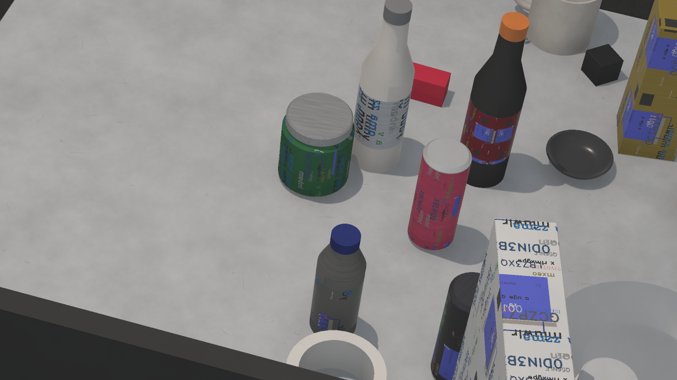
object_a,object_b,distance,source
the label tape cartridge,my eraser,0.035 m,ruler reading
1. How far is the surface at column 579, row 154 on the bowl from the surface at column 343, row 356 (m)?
0.45
